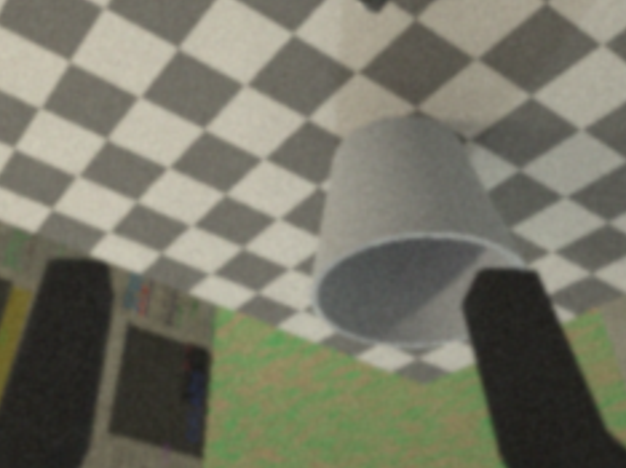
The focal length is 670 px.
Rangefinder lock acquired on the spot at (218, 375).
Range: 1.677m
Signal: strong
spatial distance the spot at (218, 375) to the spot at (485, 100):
1.508m
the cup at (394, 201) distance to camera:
0.224m
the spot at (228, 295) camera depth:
0.363m
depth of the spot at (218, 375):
1.677m
